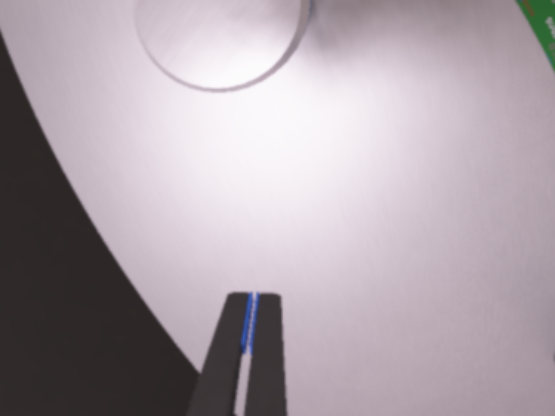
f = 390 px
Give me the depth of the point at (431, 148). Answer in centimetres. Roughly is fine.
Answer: Approximately 22 centimeters
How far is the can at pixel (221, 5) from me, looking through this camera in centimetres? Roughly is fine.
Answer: Approximately 16 centimeters
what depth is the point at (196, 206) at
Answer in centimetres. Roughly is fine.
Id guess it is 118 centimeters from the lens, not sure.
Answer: Approximately 25 centimeters
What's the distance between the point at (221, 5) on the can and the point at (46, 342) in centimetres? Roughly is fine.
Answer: Approximately 60 centimeters
